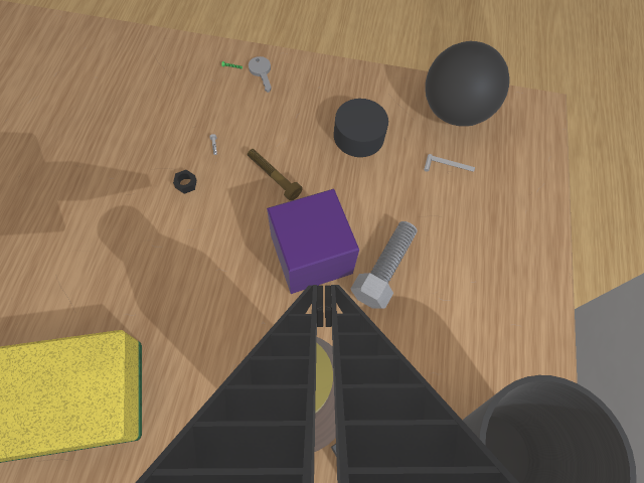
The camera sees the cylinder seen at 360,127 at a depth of 15.4 inches.
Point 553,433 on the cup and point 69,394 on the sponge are 11.5 inches apart.
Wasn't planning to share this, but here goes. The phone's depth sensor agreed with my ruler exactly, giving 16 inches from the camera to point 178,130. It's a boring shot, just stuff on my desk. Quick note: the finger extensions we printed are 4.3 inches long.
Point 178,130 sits 16 inches from the camera.
